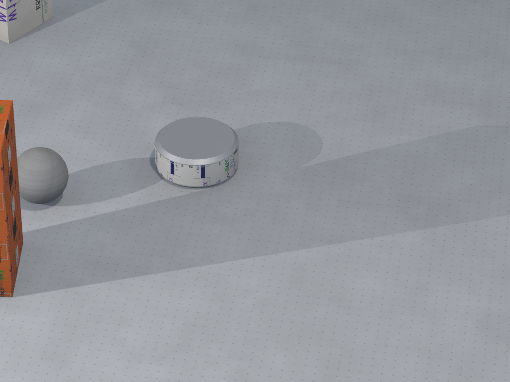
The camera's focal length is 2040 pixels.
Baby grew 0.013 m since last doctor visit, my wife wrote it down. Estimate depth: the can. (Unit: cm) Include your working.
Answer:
Actual span ≈ 8.4 cm
Endpoints: (155, 152), (238, 152)
Apparent span = 238 - 155 = 83 px
Depth = focal length · actual span / apparent span = 2040 · 8.4 / 83 = 206.5 cm
